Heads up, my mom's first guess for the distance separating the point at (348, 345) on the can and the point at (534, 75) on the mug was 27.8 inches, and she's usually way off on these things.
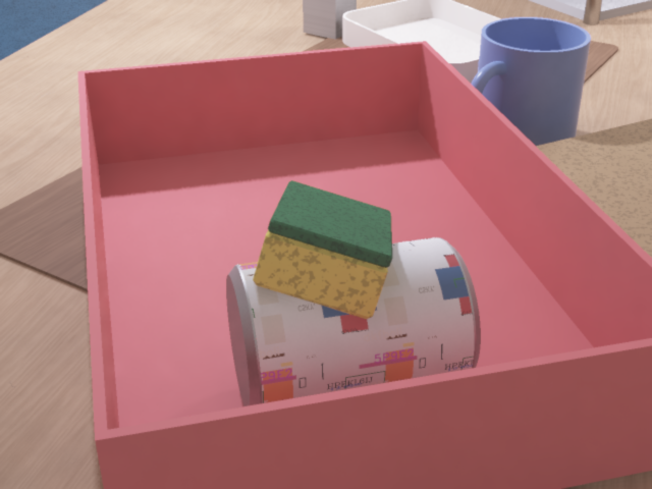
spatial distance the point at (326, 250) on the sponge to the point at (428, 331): 2.4 inches.
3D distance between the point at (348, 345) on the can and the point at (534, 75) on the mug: 13 inches.
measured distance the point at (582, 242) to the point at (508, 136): 4 inches.
